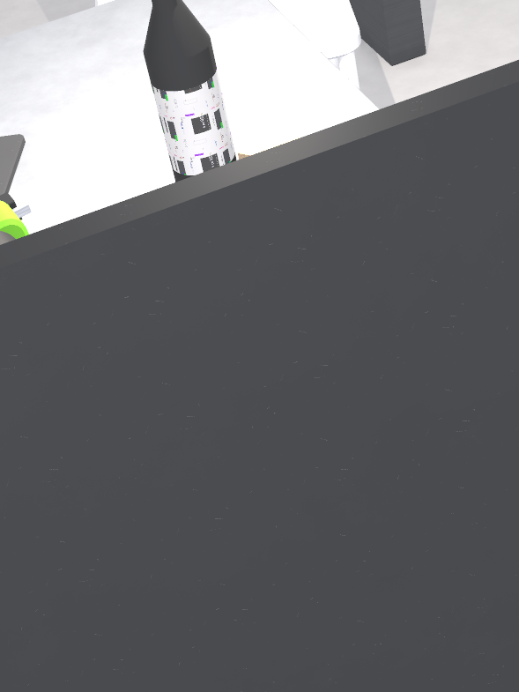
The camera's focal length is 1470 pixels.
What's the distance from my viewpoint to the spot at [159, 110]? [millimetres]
approximately 1660 mm

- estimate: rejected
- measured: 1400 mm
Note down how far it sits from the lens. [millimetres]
1400 mm

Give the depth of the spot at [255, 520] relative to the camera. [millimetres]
approximately 720 mm

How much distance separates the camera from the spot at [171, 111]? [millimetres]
approximately 1384 mm

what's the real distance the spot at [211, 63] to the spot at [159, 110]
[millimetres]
approximately 70 mm

